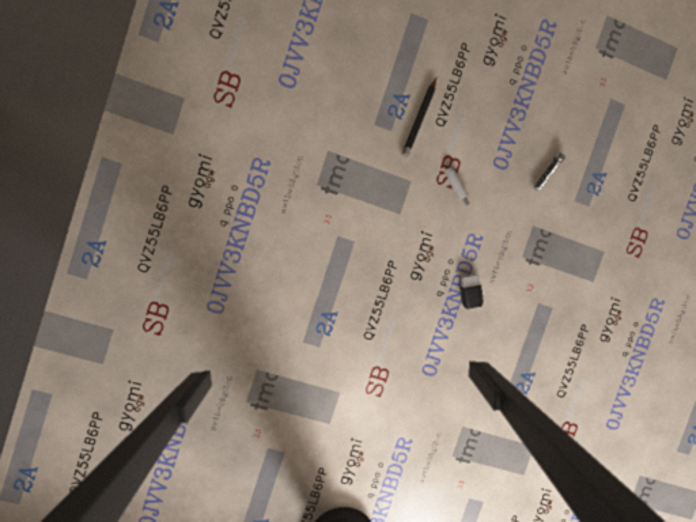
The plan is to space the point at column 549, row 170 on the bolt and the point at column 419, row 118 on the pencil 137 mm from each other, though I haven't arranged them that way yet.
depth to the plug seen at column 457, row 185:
391 mm.
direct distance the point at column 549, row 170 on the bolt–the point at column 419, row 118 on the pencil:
177 mm.
